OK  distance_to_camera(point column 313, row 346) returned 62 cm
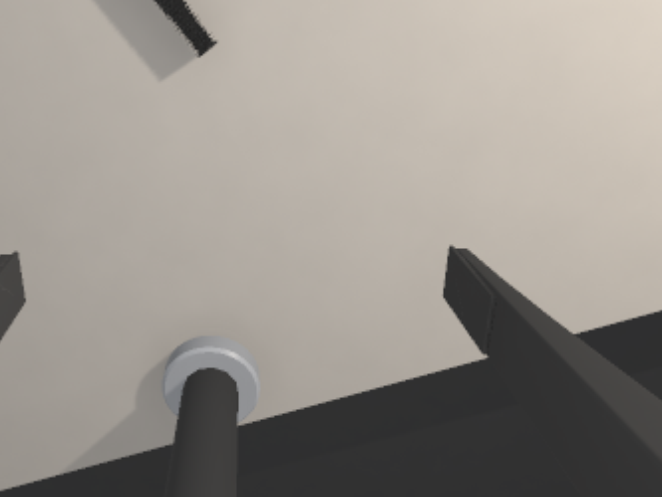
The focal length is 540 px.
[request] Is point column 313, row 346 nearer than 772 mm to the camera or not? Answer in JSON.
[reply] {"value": true}
